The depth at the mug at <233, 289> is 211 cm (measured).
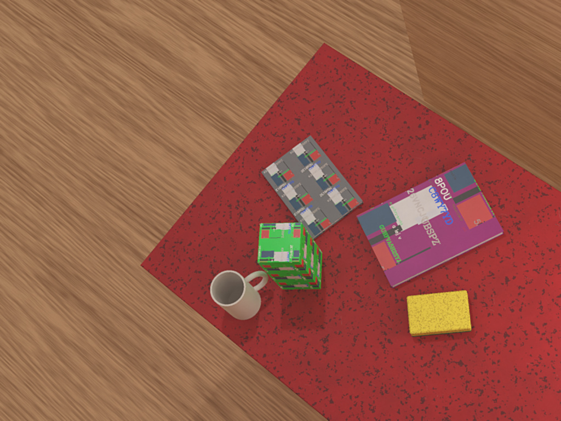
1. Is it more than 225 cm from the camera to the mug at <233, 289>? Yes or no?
no
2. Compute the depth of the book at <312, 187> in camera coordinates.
214 cm
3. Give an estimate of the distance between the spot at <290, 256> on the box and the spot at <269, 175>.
33 cm
